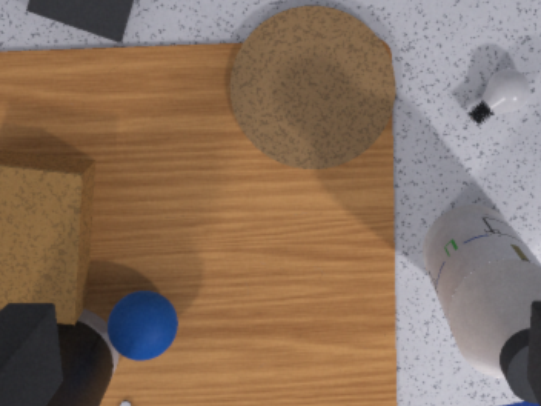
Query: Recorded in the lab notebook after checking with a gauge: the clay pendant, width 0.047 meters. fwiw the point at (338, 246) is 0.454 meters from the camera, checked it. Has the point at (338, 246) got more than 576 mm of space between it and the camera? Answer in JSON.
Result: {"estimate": false}
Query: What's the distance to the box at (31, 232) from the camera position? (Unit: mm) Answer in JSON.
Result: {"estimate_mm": 427}
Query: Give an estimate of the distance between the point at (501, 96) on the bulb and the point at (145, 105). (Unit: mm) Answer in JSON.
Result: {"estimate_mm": 201}
